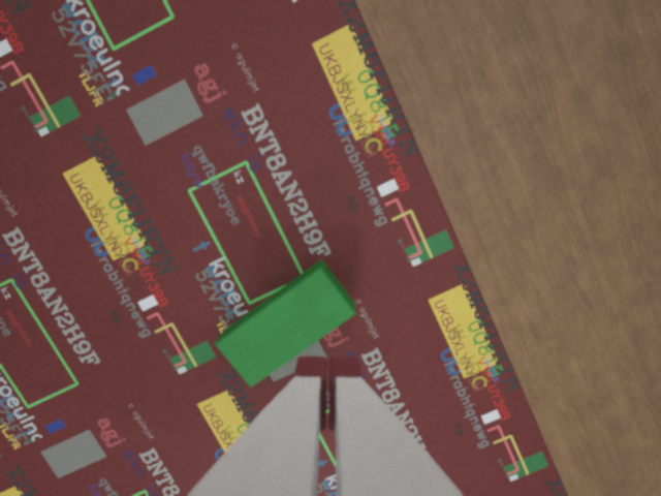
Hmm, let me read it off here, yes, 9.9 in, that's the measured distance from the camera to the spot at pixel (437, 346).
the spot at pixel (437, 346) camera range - 9.9 in
